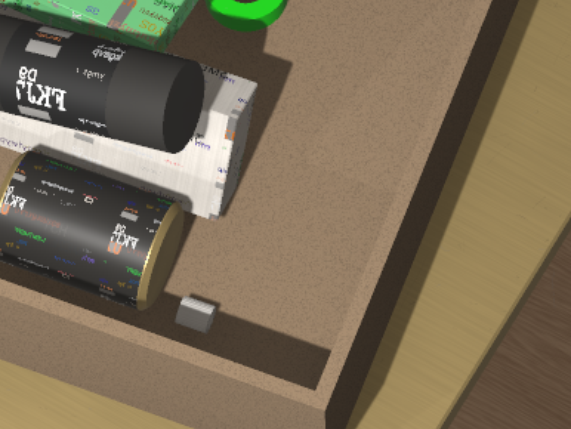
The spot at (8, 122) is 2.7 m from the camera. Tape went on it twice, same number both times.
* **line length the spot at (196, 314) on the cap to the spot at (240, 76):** 0.14 m
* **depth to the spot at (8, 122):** 2.7 m
